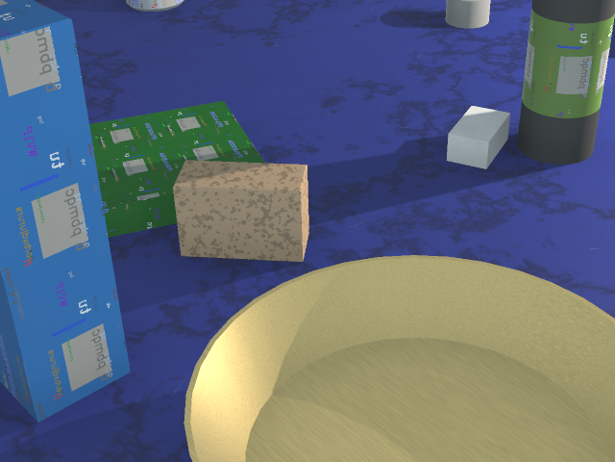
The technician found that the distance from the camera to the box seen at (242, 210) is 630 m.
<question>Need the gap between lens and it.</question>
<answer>It looks closer to 630 mm, so I'd double-check that 630 m.</answer>
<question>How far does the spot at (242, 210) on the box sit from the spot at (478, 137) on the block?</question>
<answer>214 mm</answer>
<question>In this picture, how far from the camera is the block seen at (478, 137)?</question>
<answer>741 mm</answer>
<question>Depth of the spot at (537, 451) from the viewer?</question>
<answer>494 mm</answer>
